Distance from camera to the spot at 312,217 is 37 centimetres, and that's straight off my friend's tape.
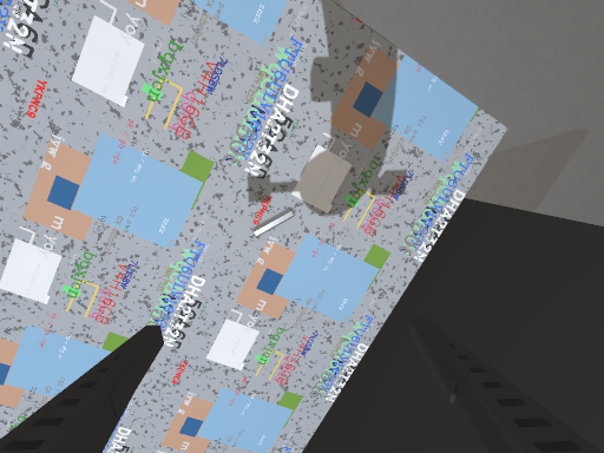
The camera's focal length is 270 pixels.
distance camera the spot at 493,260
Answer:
approximately 75.8 centimetres
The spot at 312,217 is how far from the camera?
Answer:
37 centimetres
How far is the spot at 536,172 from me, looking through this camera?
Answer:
approximately 167 centimetres
